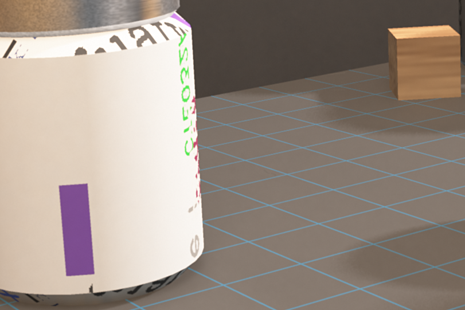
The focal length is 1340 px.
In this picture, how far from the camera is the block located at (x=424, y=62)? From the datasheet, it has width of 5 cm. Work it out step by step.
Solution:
Actual span ≈ 5.0 cm (your figure)
Endpoints: (388, 64), (460, 61)
Apparent span = sqrt((460 - 388)^2 + (64 - 61)^2) = 72 px
Distance from the camera = focal length * actual span / apparent span = 1340 * 5.0 / 72 = 93.1 cm
